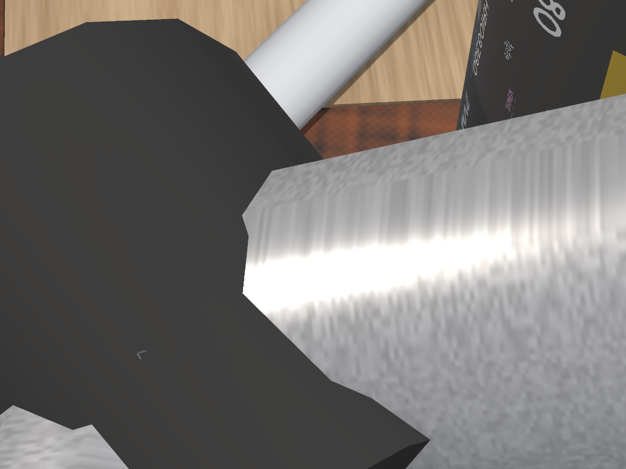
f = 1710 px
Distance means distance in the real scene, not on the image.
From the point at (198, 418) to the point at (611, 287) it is 6.2 cm.
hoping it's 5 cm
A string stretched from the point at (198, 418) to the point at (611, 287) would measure 6.2 cm.
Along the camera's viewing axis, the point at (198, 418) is 24.7 cm out.
